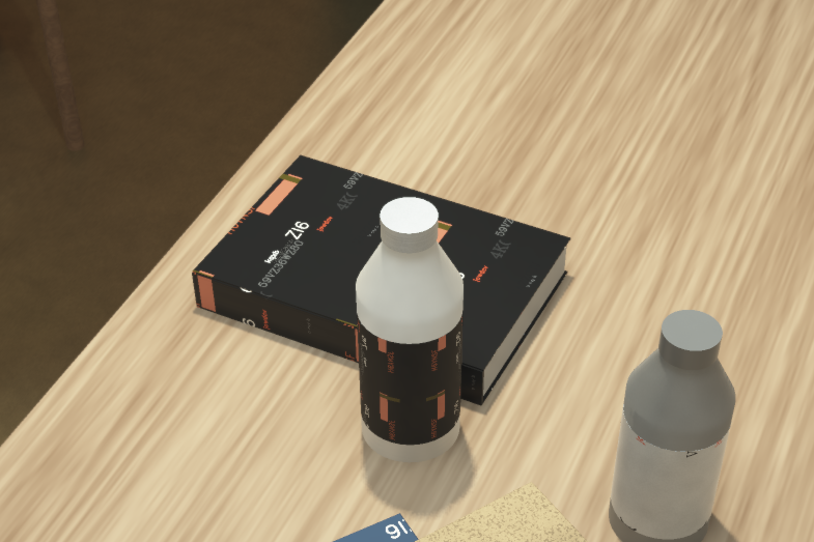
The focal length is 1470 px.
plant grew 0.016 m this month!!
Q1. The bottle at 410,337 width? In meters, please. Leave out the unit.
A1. 0.056

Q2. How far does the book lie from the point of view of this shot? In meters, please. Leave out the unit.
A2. 0.945

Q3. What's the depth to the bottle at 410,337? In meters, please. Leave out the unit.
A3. 0.78

